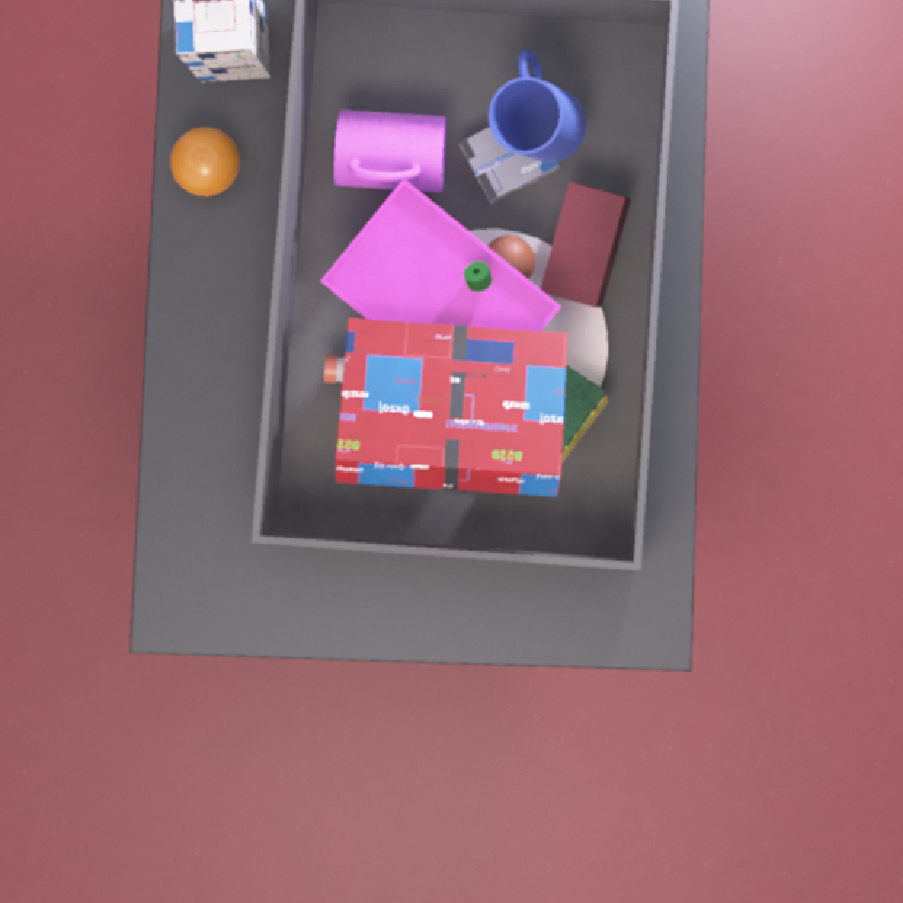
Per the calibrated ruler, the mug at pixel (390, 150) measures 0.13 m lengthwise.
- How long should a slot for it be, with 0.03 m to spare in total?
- 0.16 m
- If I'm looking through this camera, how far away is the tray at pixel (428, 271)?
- Around 3.41 m
